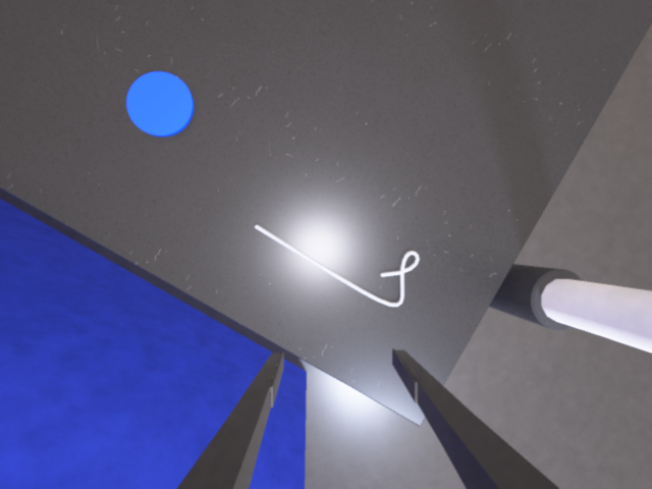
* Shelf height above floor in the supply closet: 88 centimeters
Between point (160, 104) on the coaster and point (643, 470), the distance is 242.6 centimeters.
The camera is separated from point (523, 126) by 40.5 centimeters.
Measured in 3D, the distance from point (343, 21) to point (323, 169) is 21.5 centimeters.
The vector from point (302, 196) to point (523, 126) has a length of 35 centimeters.
